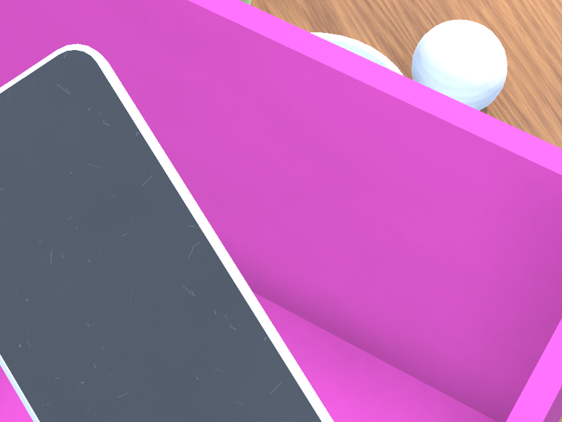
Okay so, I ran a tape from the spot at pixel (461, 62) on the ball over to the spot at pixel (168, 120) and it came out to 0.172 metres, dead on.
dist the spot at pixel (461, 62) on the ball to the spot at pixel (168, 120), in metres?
According to the information above, 0.172 metres.

